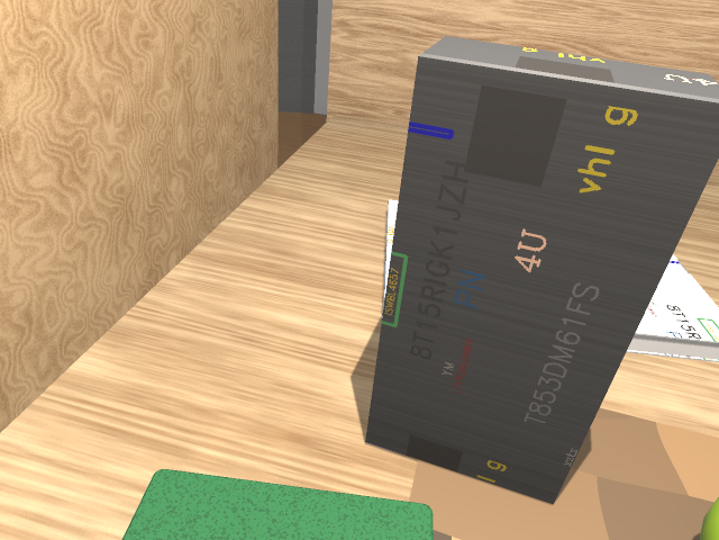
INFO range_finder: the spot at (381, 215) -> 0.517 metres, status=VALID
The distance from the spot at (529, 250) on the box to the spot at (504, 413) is 0.086 metres.
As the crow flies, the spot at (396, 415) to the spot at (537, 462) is 0.071 metres.
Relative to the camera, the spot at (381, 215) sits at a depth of 0.517 metres.
